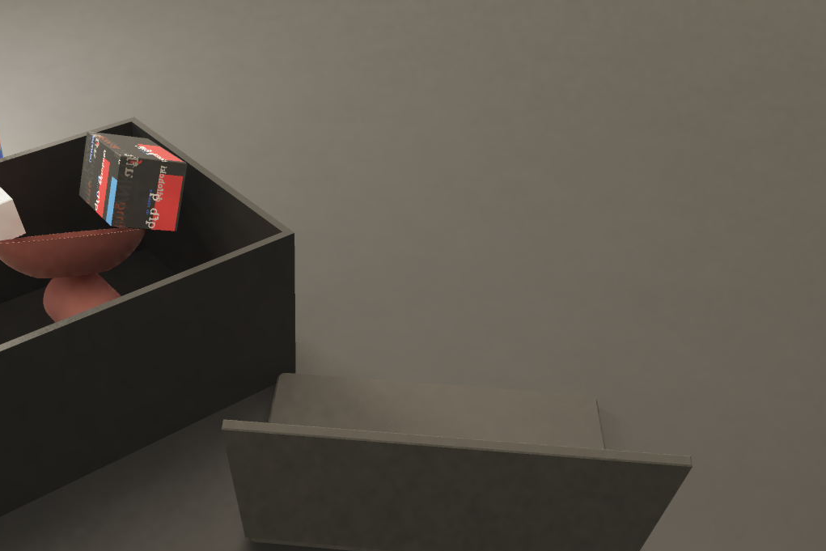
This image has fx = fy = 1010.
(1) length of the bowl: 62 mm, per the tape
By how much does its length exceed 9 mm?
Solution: 53 mm
